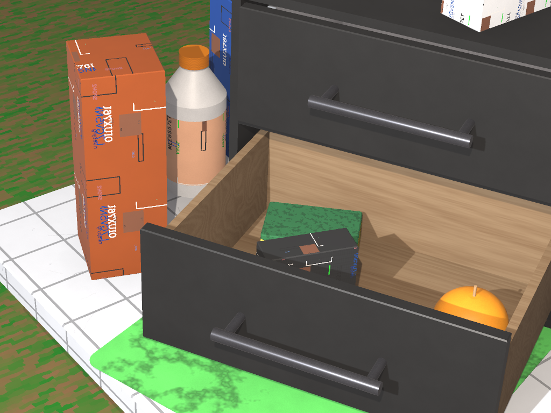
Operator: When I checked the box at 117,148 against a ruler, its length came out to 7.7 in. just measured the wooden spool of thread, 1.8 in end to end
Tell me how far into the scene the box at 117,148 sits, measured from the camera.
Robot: 38 in
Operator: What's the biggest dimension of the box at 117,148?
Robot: 7.7 in
